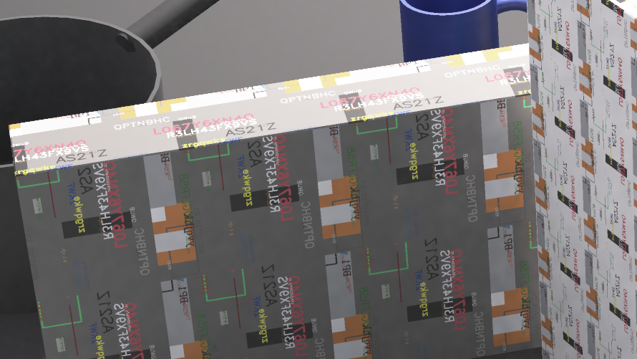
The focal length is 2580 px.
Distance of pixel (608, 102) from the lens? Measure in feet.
4.6 feet

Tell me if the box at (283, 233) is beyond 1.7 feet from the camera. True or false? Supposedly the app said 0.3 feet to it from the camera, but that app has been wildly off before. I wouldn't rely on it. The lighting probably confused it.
true

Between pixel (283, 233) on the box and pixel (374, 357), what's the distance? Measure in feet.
0.4 feet

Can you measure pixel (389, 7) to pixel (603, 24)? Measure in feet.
2 feet

